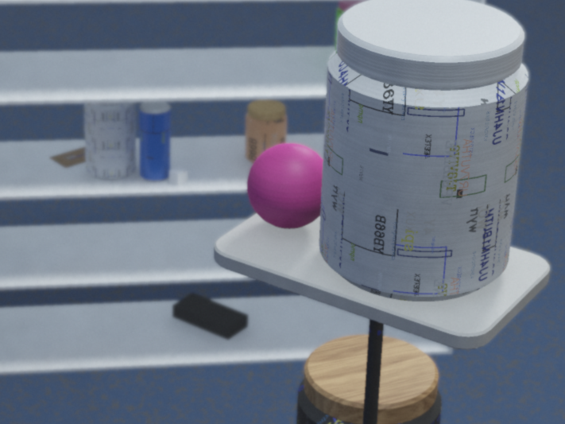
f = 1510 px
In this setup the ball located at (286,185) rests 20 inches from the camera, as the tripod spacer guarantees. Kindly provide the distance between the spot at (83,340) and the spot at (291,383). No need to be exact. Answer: around 12 inches
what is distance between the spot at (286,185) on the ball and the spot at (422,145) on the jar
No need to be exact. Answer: around 3 inches
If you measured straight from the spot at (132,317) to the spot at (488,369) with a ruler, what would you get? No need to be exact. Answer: around 20 inches
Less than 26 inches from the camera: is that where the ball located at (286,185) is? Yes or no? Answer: yes
